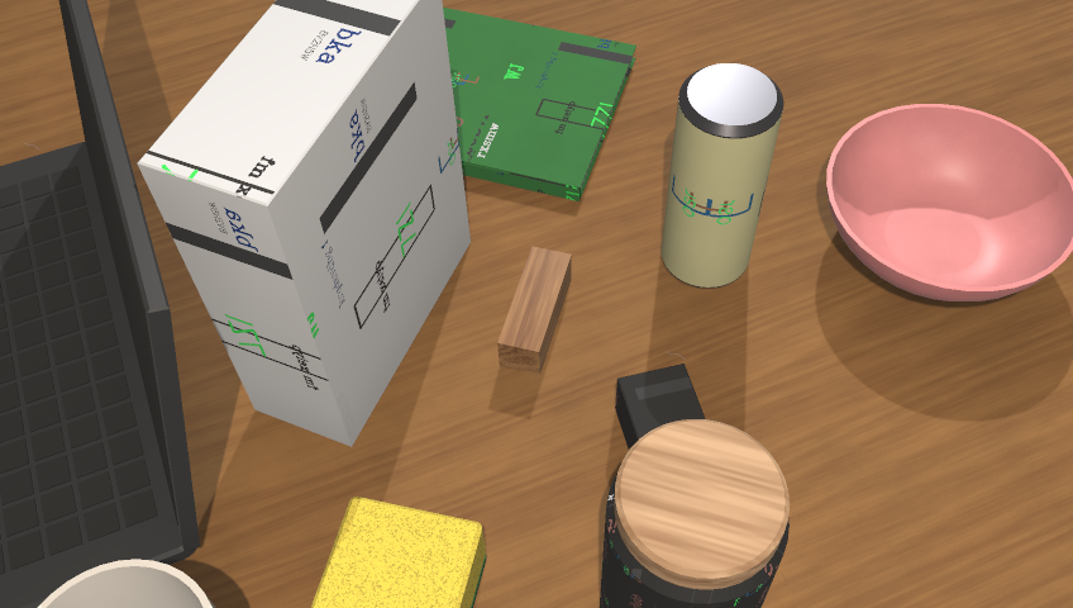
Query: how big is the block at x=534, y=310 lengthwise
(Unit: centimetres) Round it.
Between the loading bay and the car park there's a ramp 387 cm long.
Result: Maybe 7 cm.
